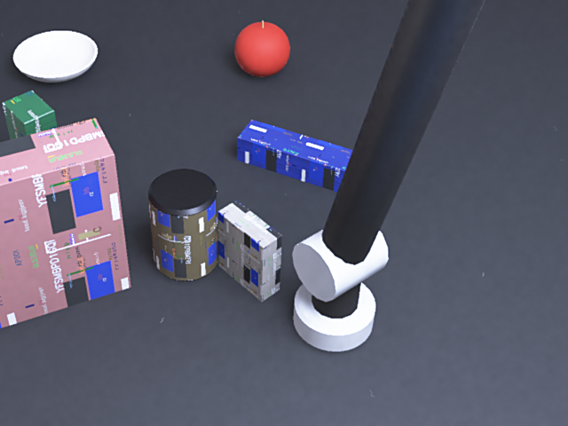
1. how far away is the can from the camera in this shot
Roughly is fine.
Roughly 95 centimetres.
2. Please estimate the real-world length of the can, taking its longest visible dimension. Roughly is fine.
Roughly 13 centimetres.
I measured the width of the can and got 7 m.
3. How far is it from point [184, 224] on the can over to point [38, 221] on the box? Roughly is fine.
Roughly 15 centimetres.
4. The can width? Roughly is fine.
About 7 centimetres, going by the photo. Is 7 m a typo?
